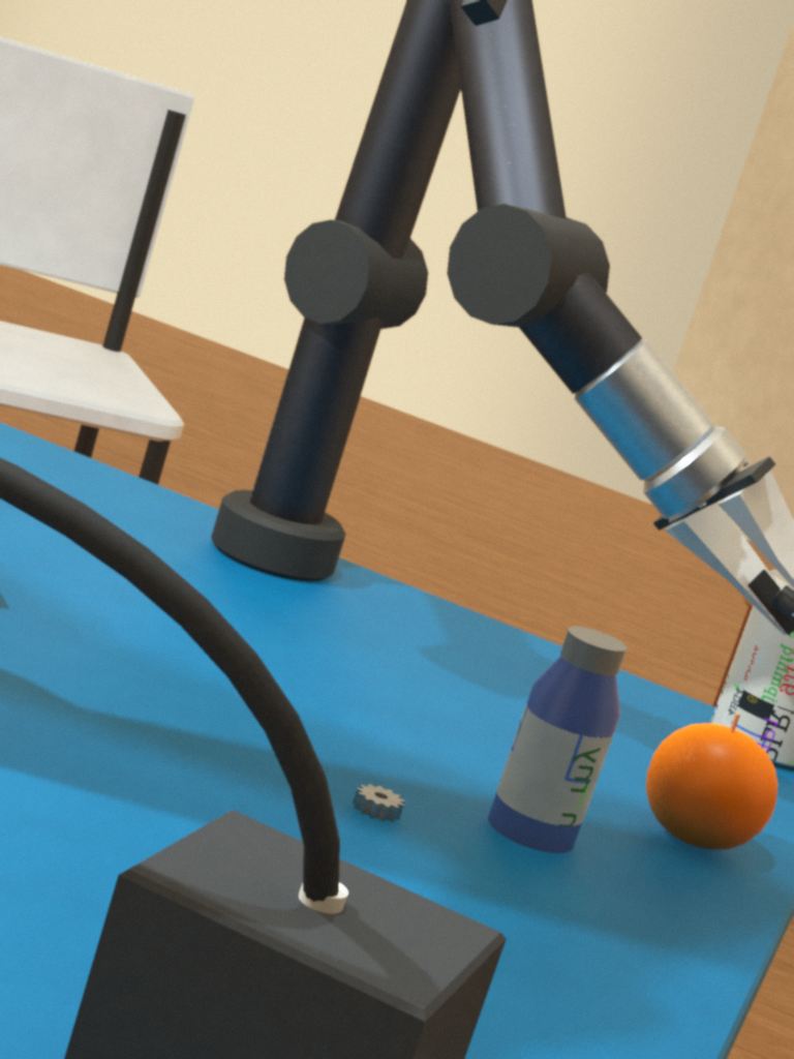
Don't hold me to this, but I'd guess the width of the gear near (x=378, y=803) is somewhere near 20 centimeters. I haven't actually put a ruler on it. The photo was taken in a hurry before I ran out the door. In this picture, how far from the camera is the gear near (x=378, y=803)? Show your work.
Real size: about 2.4 cm
Edges: (354, 795), (402, 811)
Apparent size = sqrt((402 - 354)^2 + (811 - 795)^2) = 51 px
Focal length: about 1960 px
Distance = focal length * real size / apparent size = 1960 * 2.4 / 51 = 92.2 cm
